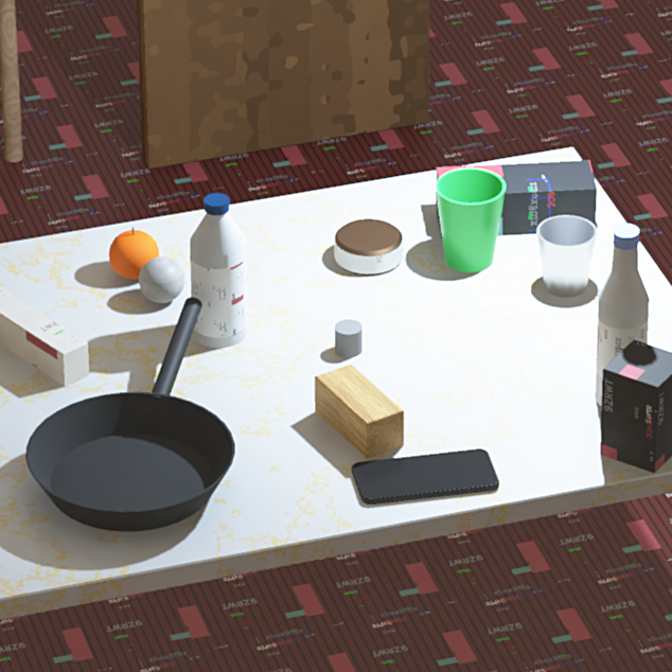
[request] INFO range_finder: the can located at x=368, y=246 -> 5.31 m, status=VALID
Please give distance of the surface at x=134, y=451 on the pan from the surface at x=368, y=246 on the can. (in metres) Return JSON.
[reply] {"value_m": 0.48}
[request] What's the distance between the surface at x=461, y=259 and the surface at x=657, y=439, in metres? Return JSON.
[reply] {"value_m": 0.48}
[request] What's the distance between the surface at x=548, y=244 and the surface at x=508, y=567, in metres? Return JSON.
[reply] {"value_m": 0.73}
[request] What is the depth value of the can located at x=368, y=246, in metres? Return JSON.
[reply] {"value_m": 5.31}
